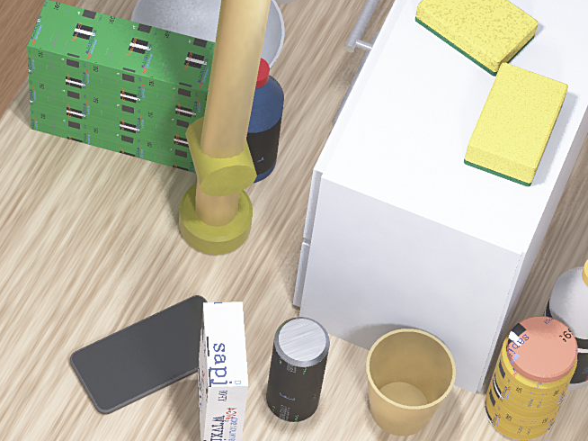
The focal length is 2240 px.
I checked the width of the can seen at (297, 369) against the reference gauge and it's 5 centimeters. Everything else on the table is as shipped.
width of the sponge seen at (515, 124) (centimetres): 6
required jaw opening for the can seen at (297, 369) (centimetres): 5
